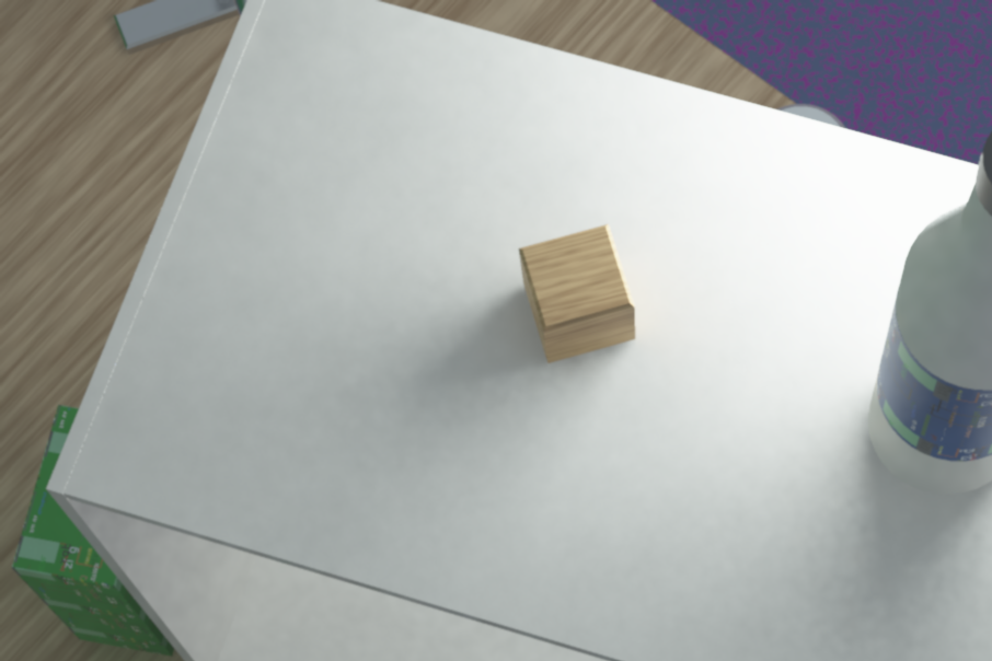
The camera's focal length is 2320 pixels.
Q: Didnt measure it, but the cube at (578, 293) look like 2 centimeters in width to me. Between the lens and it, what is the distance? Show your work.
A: Actual size: about 3.8 cm
Edge pixels: (531, 306), (626, 280)
Apparent size = sqrt((626 - 531)^2 + (306 - 280)^2) = 98 px
Depth = focal length * actual size / apparent size = 2320 * 3.8 / 98 = 90.0 cm
